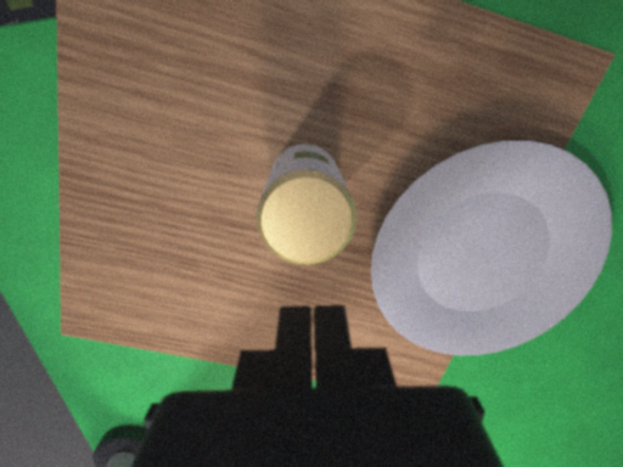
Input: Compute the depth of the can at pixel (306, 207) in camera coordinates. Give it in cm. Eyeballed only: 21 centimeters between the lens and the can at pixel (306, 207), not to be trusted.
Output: 21.5 centimeters from the camera.
